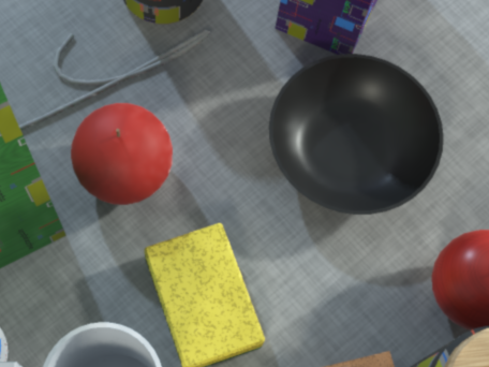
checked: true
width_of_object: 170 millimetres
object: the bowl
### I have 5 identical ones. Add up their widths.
850 millimetres

